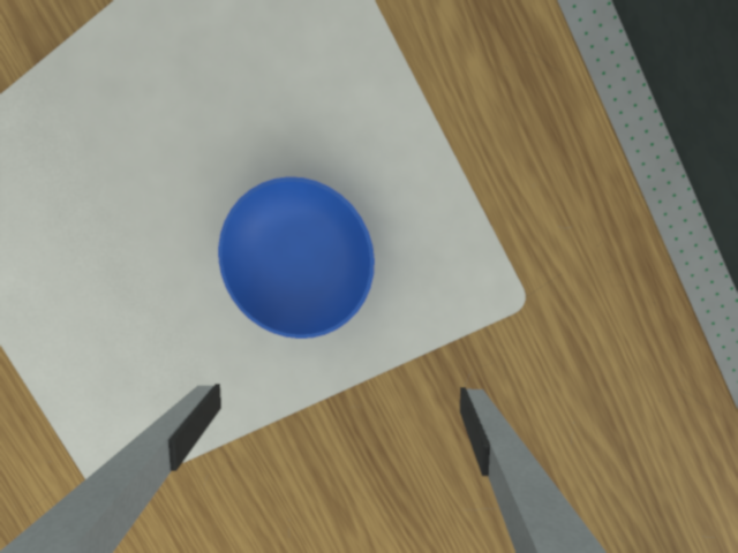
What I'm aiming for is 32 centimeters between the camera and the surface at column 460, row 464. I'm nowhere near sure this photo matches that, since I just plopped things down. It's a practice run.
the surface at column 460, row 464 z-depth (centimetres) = 36
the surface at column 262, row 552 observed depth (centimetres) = 42
